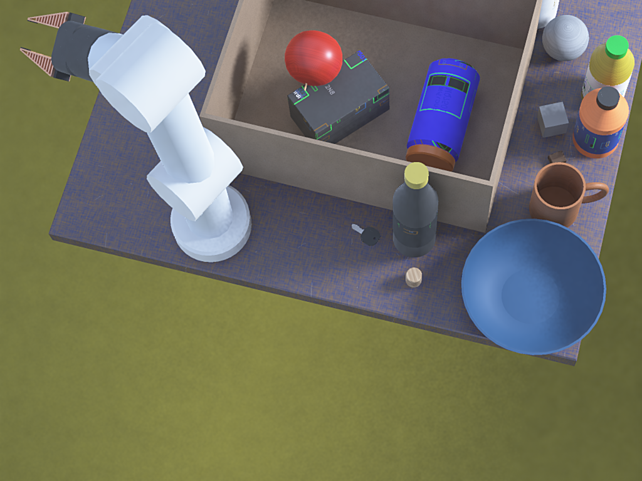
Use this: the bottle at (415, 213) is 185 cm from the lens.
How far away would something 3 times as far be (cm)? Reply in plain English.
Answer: It works out to 555 cm.
